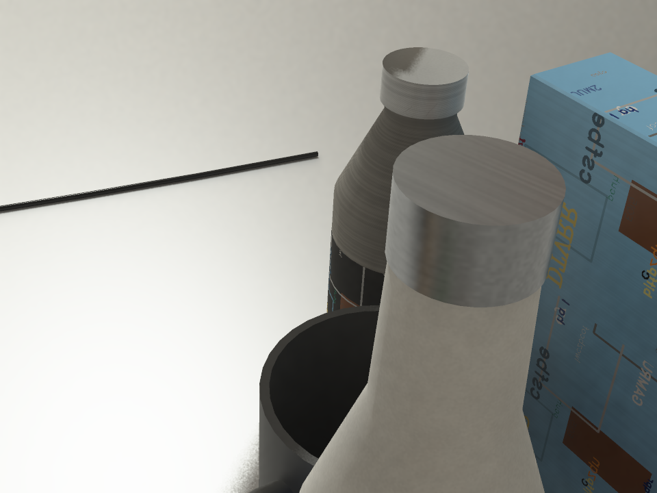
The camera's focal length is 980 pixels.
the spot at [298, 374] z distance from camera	332 mm
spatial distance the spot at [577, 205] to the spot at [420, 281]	163 mm
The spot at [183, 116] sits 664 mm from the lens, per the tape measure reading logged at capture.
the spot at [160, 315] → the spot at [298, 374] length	178 mm
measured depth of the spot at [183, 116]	664 mm
